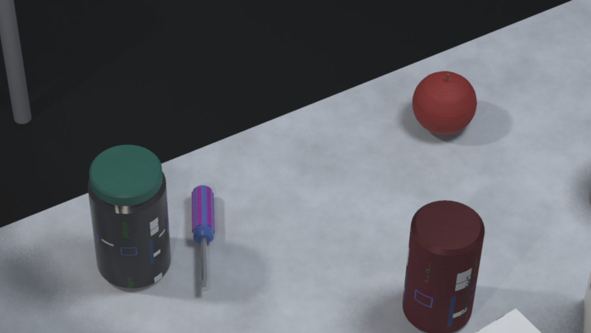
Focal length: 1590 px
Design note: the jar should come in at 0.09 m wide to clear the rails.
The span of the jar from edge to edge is 0.07 m.
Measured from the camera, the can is 1.41 m away.
